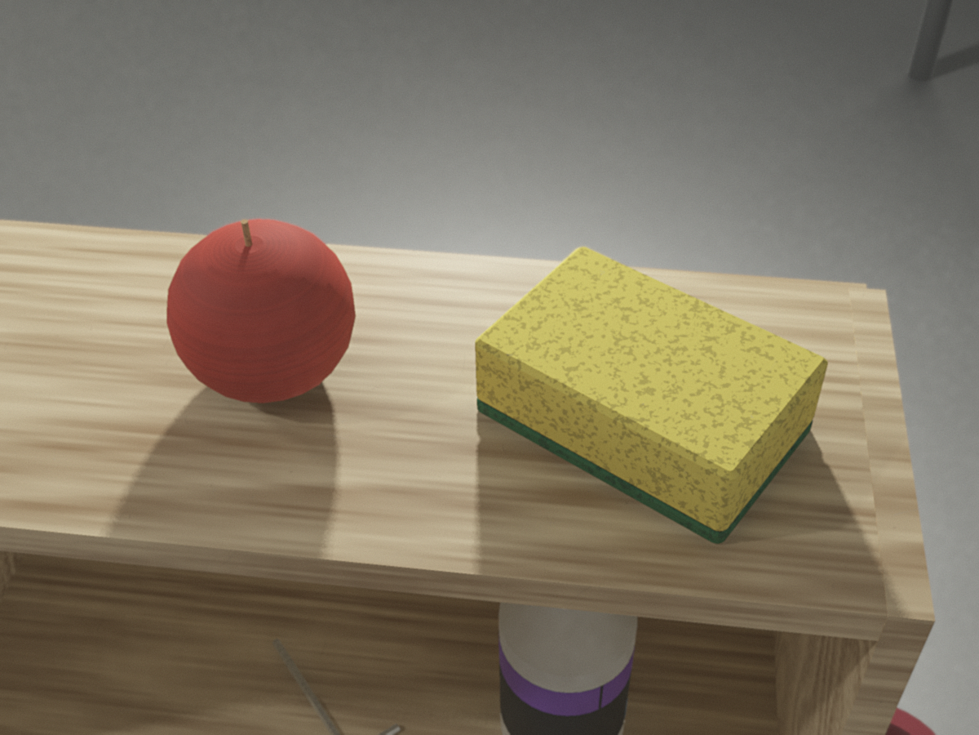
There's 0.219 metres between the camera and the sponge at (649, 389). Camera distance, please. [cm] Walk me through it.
Distance from the camera ≈ 21.9 cm (from the question)
There's nothing to calculate: the depth is 21.9 cm.
